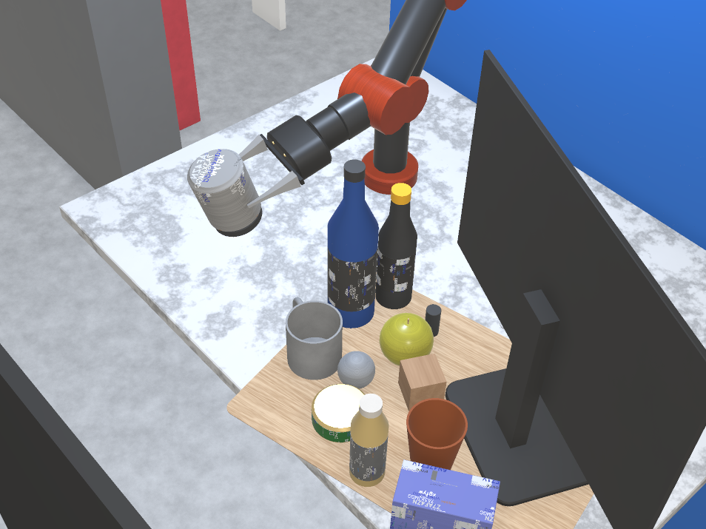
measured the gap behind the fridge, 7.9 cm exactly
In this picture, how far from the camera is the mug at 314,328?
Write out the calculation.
Real size ≈ 11.9 cm
Endpoints: (314, 300), (314, 379)
Size in the image = 379 − 300 = 79 px
Focal length ≈ 930 px
Distance = focal length × real size ÷ size in the image = 930 × 11.9 ÷ 79 = 140.1 cm
